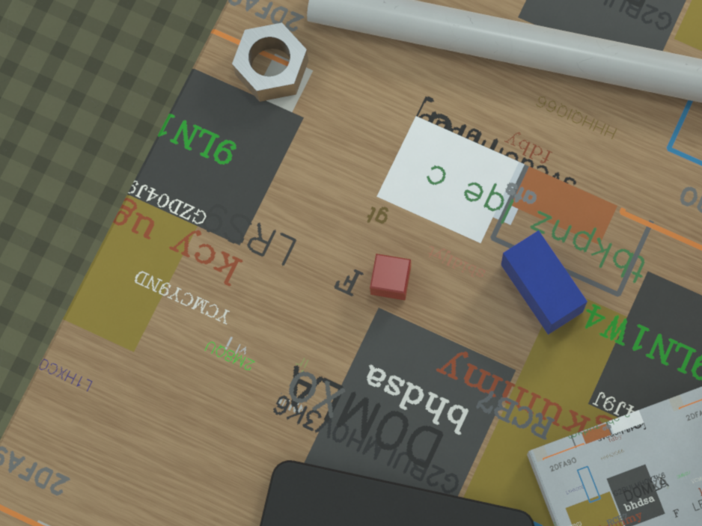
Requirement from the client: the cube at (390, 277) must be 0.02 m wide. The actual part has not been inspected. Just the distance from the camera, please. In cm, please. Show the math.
Actual span ≈ 2.1 cm
Opposite edges: (372, 273), (408, 279)
Span in pixels = √((408 − 372)² + (279 − 273)²) = 36 px
Focal length ≈ 1820 px
Depth = focal length × actual span ÷ span in pixels = 1820 × 2.1 ÷ 36 = 106.2 cm
